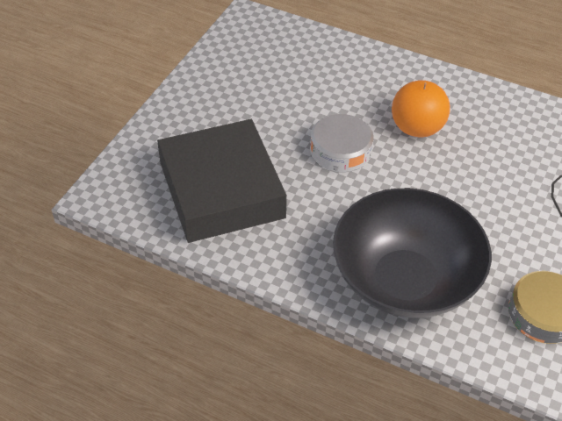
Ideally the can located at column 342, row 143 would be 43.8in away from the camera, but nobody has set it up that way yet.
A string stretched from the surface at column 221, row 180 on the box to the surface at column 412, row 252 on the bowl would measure 10.1in.
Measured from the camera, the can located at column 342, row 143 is 46.3in away.
